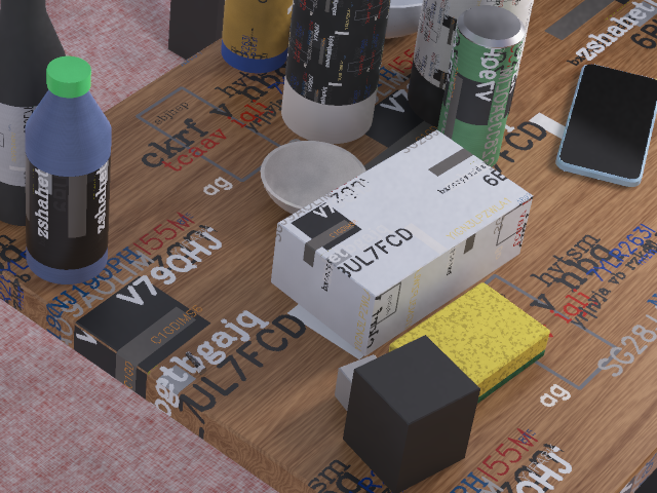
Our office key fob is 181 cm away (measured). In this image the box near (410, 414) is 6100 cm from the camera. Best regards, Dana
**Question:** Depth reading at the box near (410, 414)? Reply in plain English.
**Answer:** 6100 cm can't be right. It looks like about 122 cm.

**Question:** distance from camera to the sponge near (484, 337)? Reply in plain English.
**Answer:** About 135 cm.

